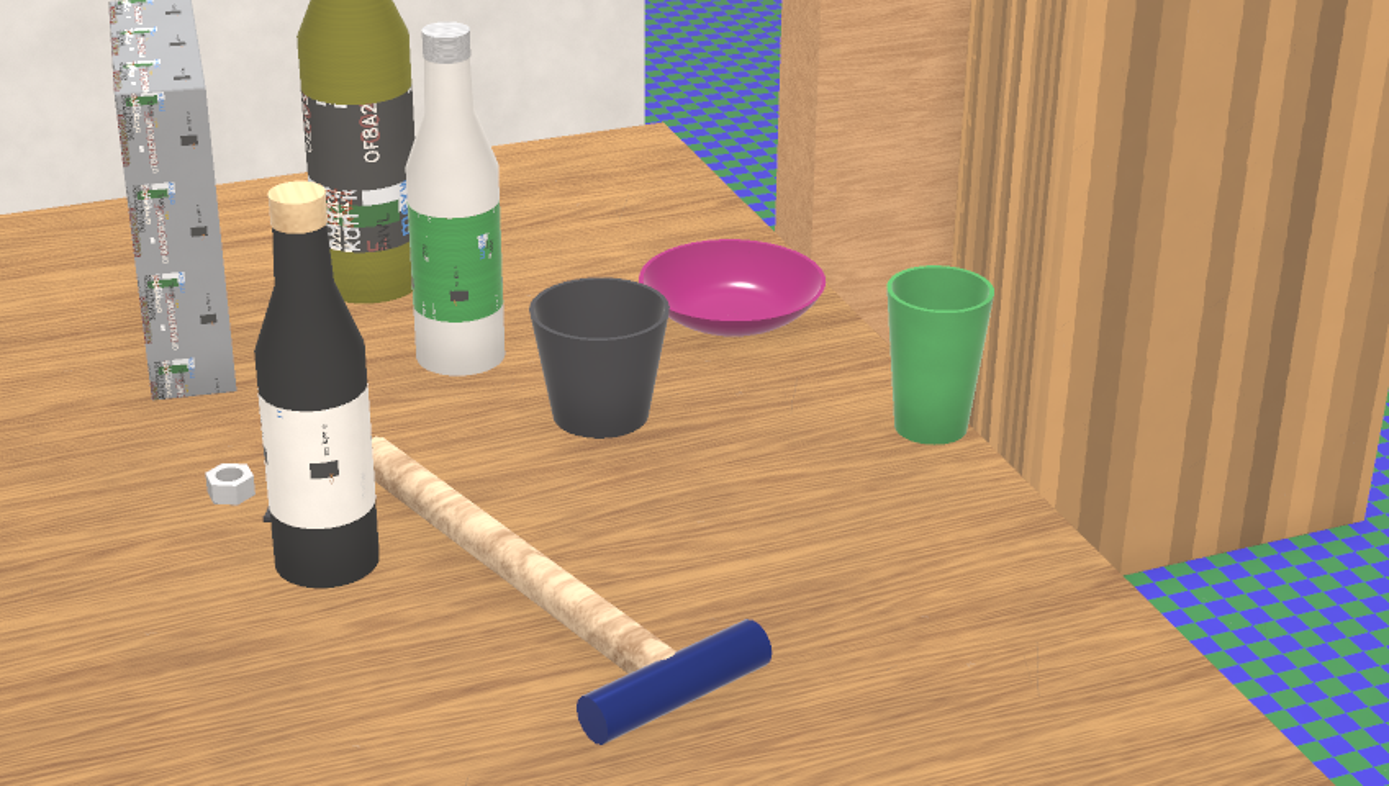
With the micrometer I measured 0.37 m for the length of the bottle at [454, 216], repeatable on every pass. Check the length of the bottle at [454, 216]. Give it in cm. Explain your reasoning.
True span ≈ 37.0 cm (as stated)
Answer: 37.0 cm
